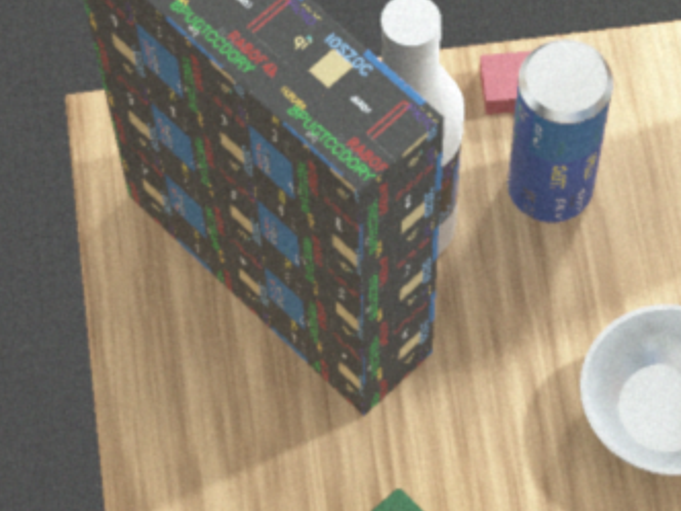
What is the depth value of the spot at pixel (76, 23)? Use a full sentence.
The camera depth at the spot at pixel (76, 23) is 2.3 metres.
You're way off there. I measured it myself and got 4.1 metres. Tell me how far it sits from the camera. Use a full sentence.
Measured from the camera, the spot at pixel (76, 23) is 4.1 metres away.
